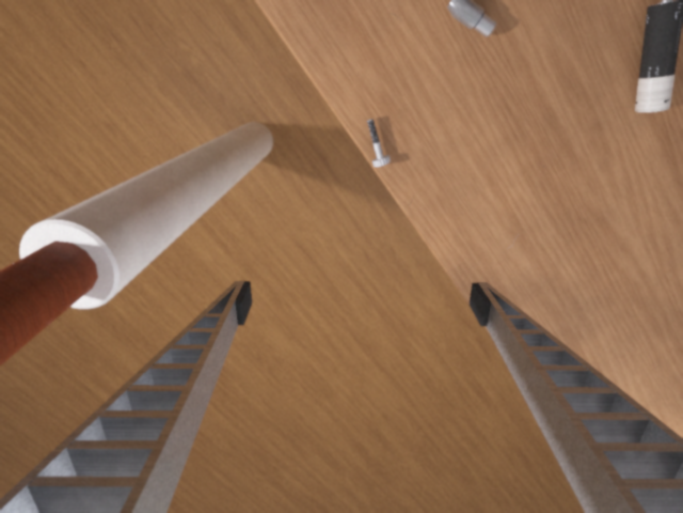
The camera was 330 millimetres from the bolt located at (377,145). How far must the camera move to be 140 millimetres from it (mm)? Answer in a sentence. Going by the figure you gave, it's 190 millimetres.
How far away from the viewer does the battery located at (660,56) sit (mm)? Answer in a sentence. The depth is 287 millimetres.
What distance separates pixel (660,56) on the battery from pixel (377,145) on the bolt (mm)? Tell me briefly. Straight line: 205 millimetres.
